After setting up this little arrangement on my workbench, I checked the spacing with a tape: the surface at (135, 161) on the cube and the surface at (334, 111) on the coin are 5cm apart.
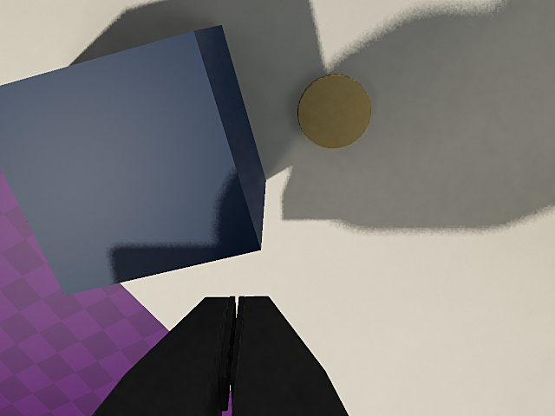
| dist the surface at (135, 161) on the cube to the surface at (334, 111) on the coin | 5cm. |
